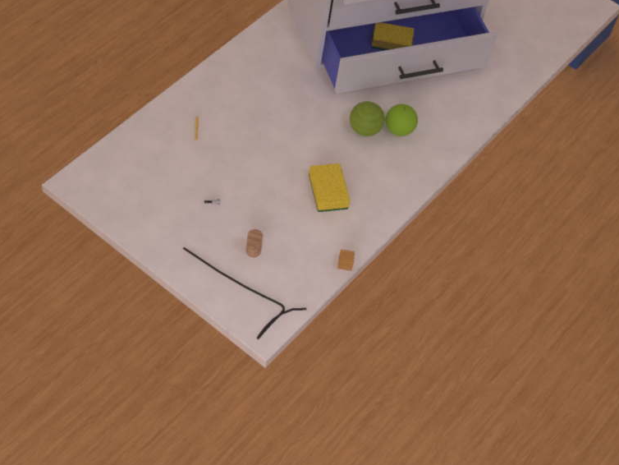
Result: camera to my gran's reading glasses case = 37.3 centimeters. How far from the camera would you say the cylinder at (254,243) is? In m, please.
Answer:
Along the camera's viewing axis, the cylinder at (254,243) is 2.48 m out.
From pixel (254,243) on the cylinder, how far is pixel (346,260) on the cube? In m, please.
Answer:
In the real scene, pixel (254,243) on the cylinder and pixel (346,260) on the cube are separated by 0.2 m, point to point.
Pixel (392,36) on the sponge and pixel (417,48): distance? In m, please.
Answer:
The distance from pixel (392,36) on the sponge to pixel (417,48) is 0.14 m.
